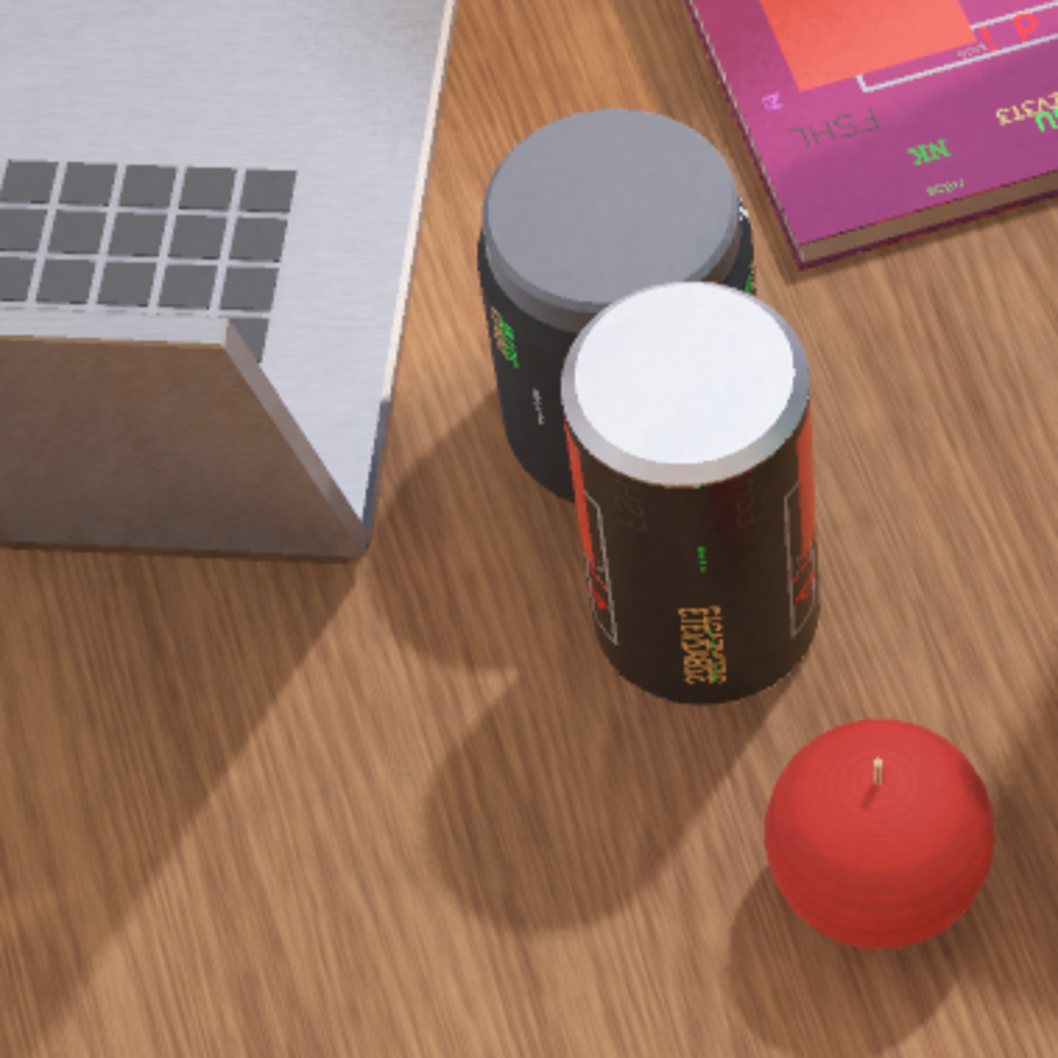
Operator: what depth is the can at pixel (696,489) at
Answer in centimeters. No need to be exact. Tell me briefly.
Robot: Maybe 99 centimeters.
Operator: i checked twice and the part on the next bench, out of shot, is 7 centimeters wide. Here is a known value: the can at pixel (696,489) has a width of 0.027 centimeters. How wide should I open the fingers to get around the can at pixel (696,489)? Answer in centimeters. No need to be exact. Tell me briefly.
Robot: It looks closer to 6 centimeters, so I'd double-check that 0.027 centimeters.
